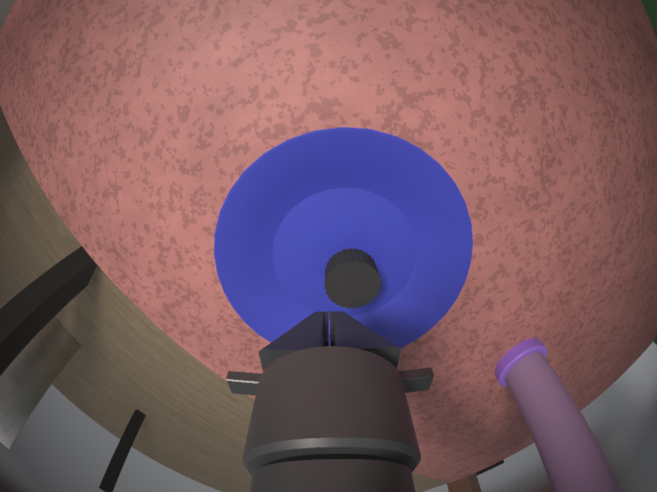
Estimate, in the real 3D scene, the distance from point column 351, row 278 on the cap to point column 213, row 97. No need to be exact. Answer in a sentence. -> Going straight from point column 351, row 278 on the cap to point column 213, row 97 covers 7 inches.
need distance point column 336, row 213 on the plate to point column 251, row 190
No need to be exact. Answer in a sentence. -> The 3D distance between point column 336, row 213 on the plate and point column 251, row 190 comes to 3 inches.
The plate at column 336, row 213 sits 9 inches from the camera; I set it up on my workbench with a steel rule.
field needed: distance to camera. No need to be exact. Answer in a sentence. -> The camera is separated from the plate at column 336, row 213 by 9 inches.
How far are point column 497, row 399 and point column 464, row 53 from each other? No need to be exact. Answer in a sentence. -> The direct distance between point column 497, row 399 and point column 464, row 53 works out to 21 inches.
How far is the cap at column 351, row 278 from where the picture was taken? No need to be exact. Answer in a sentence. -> The z-distance from the camera to the cap at column 351, row 278 is 9 inches.
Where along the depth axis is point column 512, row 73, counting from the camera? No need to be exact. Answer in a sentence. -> Measured from the camera, point column 512, row 73 is 7 inches away.
